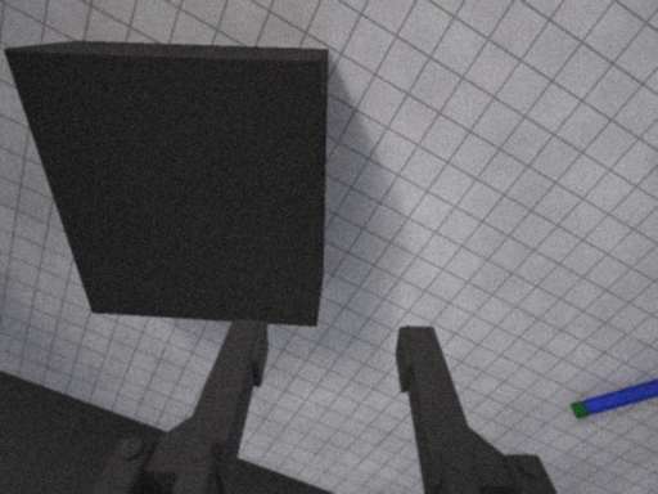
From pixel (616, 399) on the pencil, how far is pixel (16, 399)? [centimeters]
Approximately 167.1 cm.
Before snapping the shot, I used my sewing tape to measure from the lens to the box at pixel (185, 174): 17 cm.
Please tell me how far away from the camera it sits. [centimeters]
17 cm.
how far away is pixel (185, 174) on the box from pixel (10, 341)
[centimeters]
Approximately 22.9 cm.
